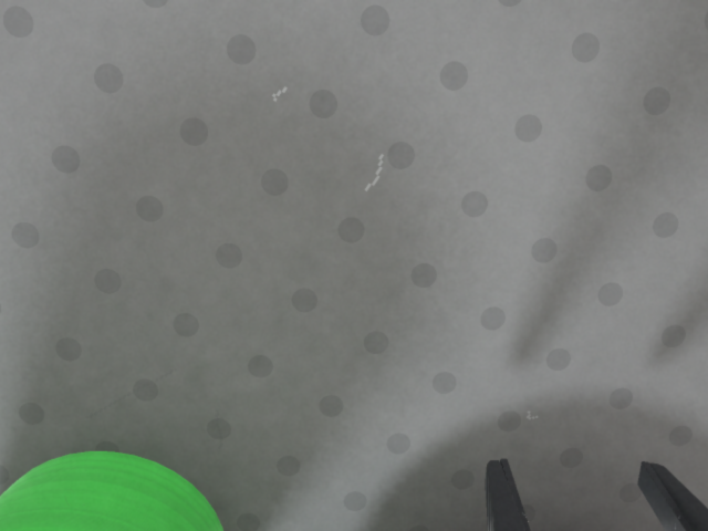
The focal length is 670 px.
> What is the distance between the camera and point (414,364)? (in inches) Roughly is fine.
6
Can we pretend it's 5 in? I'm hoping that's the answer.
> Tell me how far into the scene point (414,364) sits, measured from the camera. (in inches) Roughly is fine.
6
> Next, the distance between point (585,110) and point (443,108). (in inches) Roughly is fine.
1
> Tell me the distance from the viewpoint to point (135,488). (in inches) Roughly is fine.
6
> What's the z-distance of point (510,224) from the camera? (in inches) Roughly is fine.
6
